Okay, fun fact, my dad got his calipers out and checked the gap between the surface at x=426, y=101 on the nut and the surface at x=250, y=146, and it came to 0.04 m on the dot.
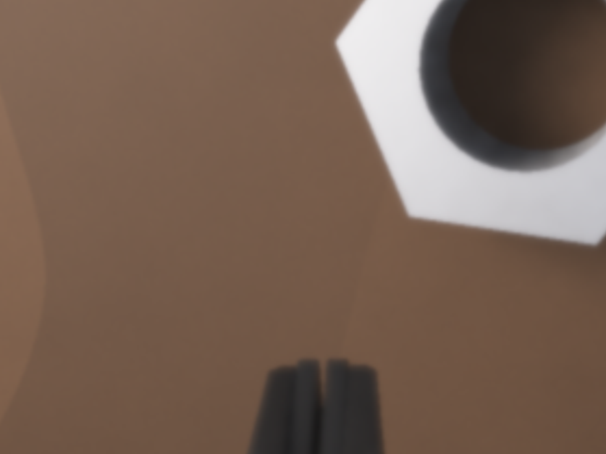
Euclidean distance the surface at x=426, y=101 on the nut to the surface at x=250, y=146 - 0.04 m.
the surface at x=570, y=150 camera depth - 0.18 m.
